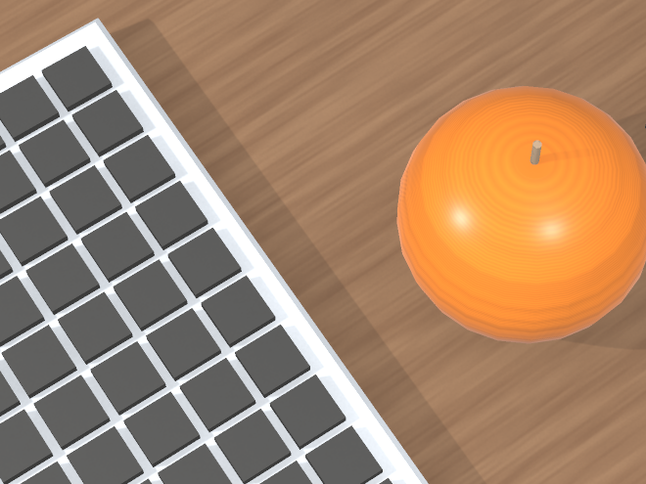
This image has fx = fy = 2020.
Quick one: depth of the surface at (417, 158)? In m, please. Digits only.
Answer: 0.582
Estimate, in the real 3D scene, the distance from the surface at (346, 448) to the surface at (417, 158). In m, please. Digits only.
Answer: 0.086
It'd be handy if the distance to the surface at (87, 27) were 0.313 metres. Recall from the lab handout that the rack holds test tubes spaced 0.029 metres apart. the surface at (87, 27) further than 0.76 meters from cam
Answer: No.
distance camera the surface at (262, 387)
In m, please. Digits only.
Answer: 0.591
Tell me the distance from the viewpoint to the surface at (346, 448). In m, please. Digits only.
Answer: 0.583
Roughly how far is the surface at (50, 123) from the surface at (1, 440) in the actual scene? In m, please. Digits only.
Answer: 0.105
